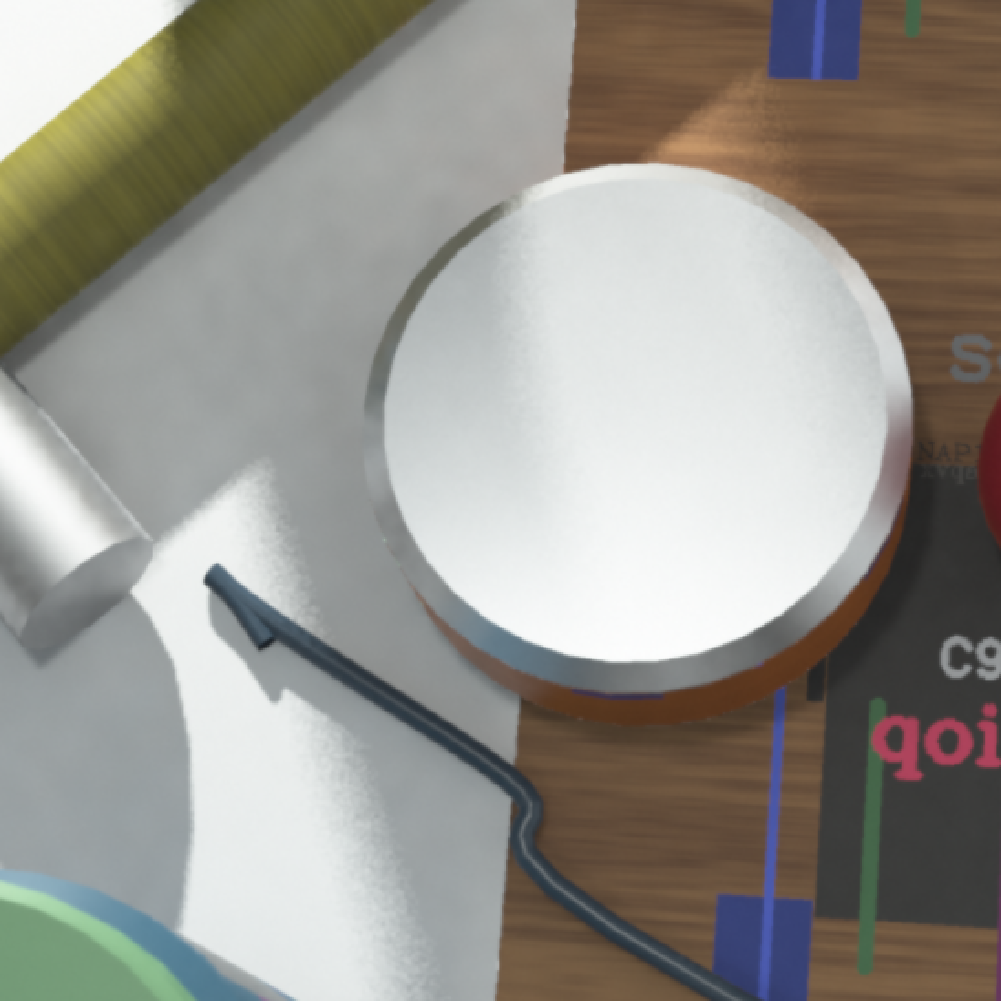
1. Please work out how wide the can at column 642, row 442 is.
Close to 0.08 metres.
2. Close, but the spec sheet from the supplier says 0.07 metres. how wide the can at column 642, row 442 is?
Based on your figure, 0.07 metres.
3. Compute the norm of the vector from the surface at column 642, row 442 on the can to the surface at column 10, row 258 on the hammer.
Straight line: 0.09 metres.
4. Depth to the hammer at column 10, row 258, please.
It's 0.41 metres away.
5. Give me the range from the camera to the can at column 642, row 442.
That's 0.38 metres.
